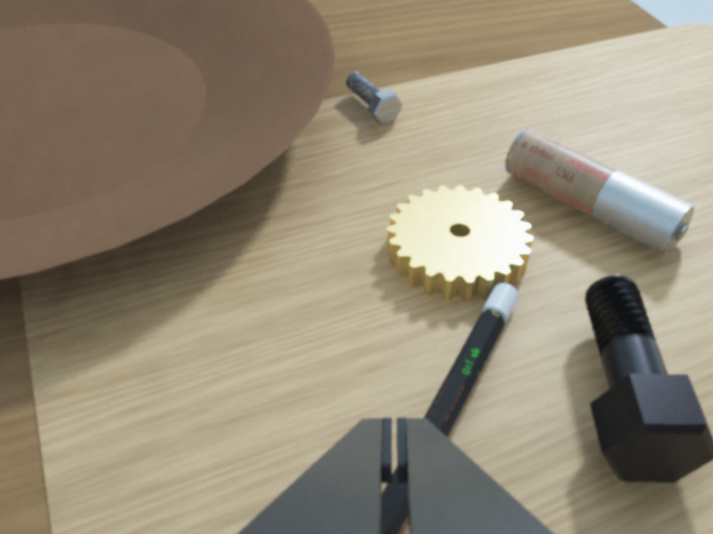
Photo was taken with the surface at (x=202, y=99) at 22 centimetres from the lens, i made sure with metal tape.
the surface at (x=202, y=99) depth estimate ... 22 centimetres
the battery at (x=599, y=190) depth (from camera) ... 17.6 centimetres
